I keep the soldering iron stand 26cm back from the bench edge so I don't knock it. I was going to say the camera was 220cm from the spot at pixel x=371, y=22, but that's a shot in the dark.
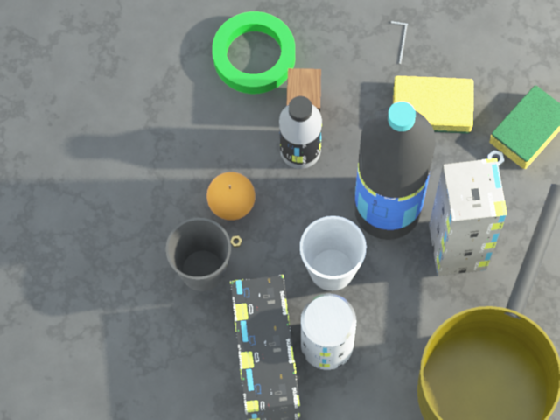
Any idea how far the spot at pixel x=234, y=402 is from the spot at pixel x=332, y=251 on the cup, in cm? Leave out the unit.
24

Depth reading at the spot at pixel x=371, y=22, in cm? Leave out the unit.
214

